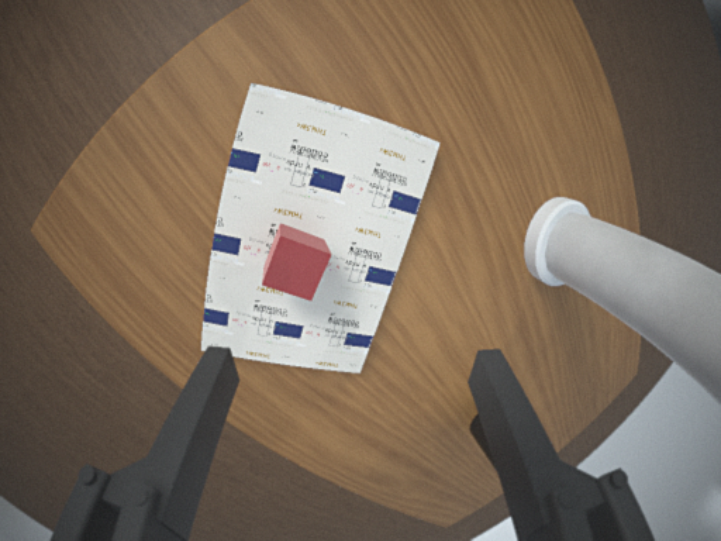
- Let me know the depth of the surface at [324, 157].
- 0.203 m.
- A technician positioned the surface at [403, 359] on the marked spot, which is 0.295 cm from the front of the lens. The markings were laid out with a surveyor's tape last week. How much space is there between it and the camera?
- Roughly 0.295 m. The 0.295 cm figure must have the wrong number or unit.
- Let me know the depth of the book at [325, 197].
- 0.213 m.
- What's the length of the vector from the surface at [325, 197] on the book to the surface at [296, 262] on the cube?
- 0.052 m.
